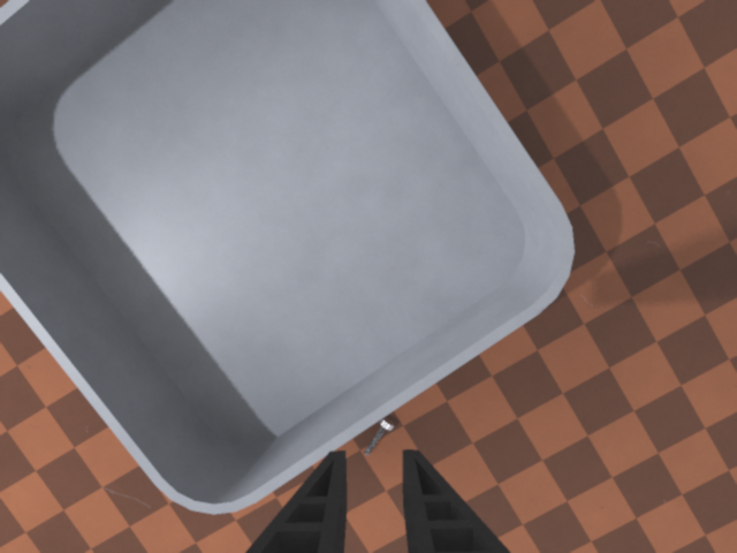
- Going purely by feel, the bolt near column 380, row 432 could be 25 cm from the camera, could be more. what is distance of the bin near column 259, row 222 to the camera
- About 33.9 cm.
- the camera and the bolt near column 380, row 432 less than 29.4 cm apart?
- No.
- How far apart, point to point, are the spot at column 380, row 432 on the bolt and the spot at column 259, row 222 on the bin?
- About 16 cm.
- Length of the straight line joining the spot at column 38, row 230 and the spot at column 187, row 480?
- About 18 cm.
